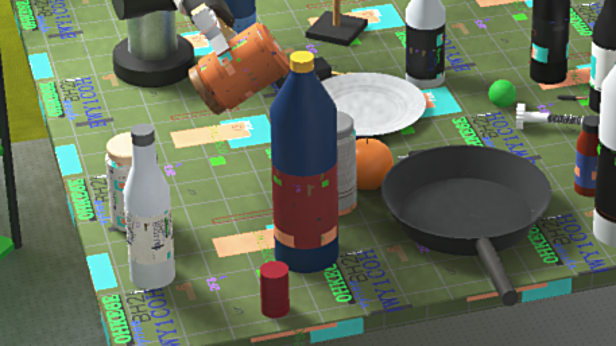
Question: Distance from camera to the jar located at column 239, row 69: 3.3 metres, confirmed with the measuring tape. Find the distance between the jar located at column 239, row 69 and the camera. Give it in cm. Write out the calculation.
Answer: Distance from the camera ≈ 330.0 cm (your figure)
There's nothing to calculate: the depth is 330.0 cm.
